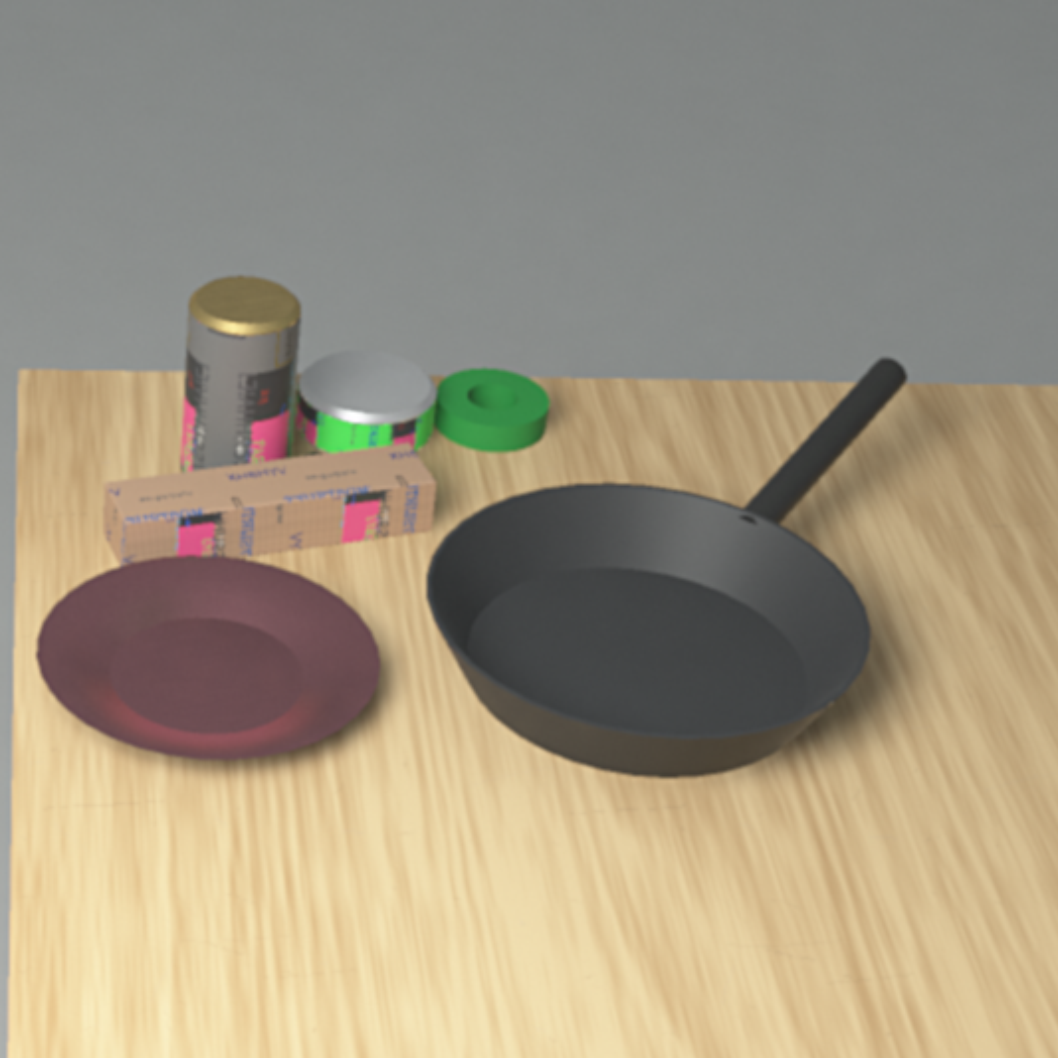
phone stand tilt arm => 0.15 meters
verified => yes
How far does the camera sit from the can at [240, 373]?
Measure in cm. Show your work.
Actual size ≈ 11.2 cm
Opposite edges: (236, 465), (246, 275)
Apparent size = √((246 - 236)² + (465 - 275)²) = 190 px
Focal length ≈ 2860 px
Distance = focal length · actual size / apparent size = 2860 · 11.2 / 190 = 168.6 cm
